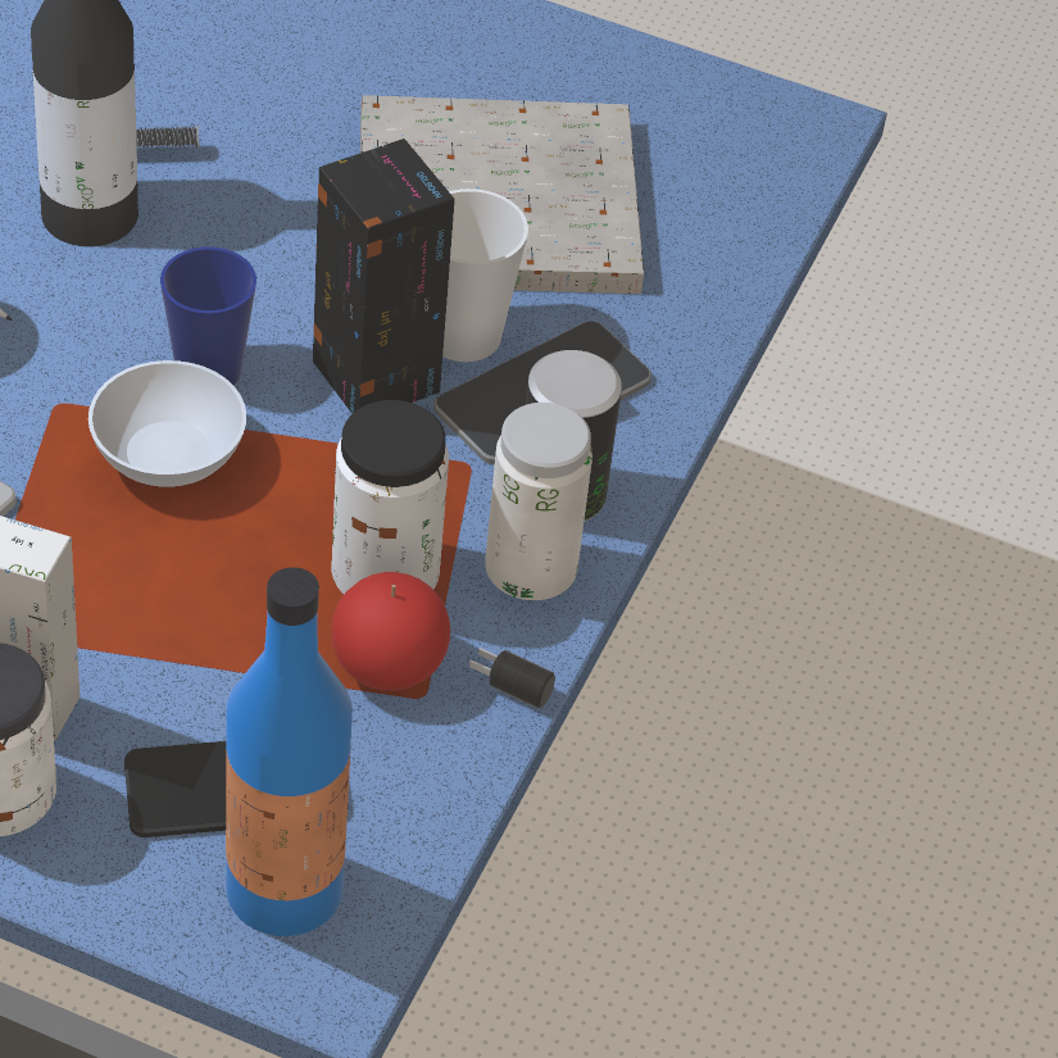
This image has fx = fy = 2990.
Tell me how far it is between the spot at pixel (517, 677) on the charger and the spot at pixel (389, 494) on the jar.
around 16cm
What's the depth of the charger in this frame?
around 204cm
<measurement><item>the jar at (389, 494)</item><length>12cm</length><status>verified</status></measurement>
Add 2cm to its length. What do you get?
14cm
